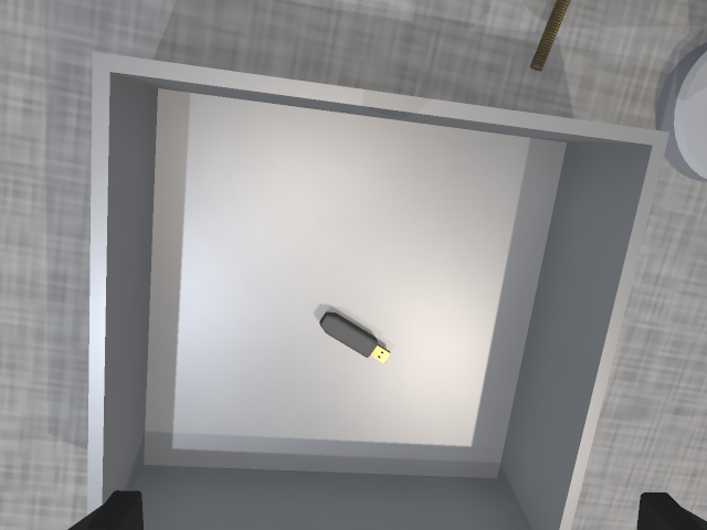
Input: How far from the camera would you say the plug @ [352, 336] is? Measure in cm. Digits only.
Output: 33.3
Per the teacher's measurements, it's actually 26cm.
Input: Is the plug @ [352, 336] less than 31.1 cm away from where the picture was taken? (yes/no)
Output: Yes
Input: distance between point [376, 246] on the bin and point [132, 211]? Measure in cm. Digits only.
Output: 11.1
